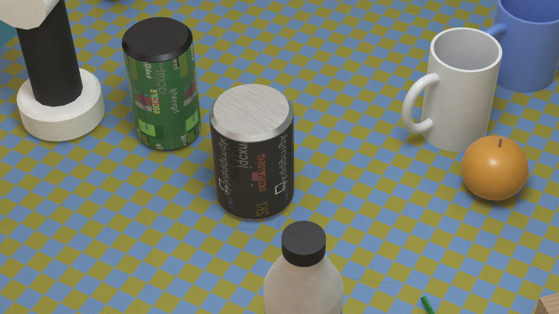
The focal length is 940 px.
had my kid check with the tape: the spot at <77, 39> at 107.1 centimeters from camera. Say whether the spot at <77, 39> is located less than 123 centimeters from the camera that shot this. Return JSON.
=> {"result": true}
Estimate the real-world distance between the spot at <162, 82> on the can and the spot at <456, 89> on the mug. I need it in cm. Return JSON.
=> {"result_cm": 27.3}
